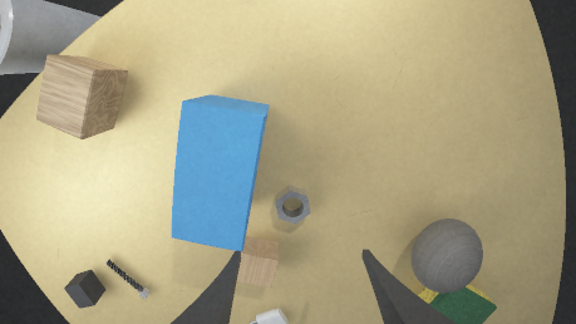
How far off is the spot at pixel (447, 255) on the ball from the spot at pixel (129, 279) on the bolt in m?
0.29m

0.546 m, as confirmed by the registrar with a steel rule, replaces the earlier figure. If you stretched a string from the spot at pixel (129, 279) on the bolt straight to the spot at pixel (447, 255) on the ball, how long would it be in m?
0.546m

